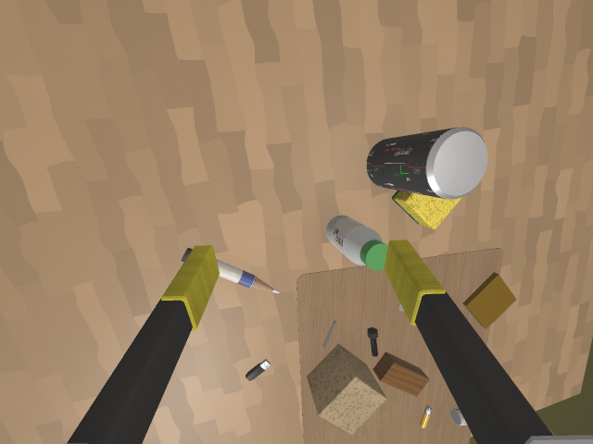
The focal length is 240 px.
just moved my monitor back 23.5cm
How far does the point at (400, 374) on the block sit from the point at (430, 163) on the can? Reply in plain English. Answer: The distance from the point at (430, 163) on the can to the point at (400, 374) on the block is 36.3cm.
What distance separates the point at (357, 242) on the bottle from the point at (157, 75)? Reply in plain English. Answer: The 3D distance between the point at (357, 242) on the bottle and the point at (157, 75) comes to 27.9cm.
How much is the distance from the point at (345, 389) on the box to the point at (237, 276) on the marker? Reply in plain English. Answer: In the real scene, the point at (345, 389) on the box and the point at (237, 276) on the marker are separated by 21.5cm, point to point.
